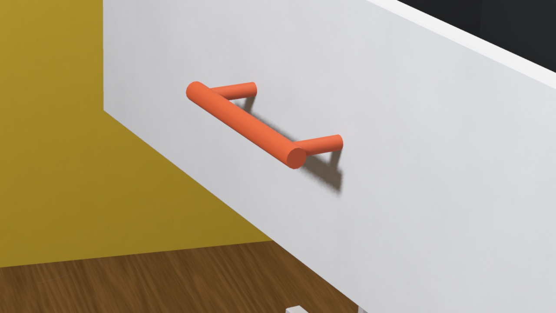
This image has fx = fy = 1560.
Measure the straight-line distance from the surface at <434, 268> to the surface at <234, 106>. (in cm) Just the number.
14.7

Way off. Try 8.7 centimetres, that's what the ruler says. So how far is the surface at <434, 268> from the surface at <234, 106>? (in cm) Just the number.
8.7

